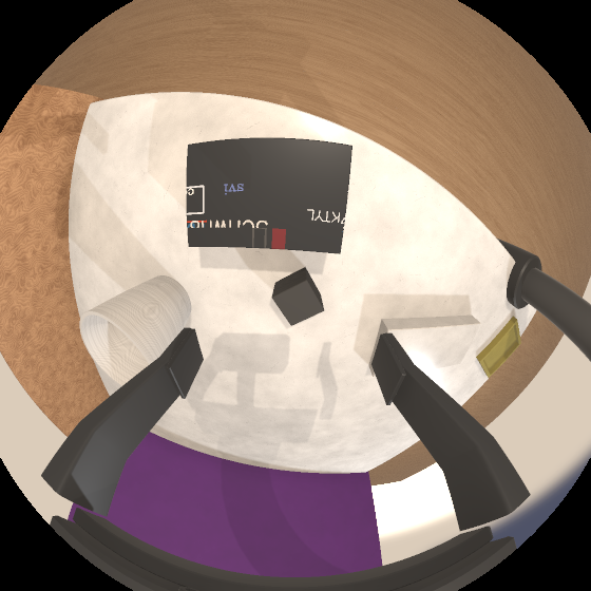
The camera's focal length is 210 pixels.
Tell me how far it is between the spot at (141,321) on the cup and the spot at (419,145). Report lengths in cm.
Roughly 111.3 cm.

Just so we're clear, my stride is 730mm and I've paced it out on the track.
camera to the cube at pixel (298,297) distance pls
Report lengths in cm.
Roughly 17 cm.

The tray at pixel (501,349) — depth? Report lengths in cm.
Roughly 25.2 cm.

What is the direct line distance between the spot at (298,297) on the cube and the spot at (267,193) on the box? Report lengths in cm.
Roughly 8.4 cm.

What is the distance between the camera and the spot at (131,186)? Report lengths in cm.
Roughly 14.9 cm.

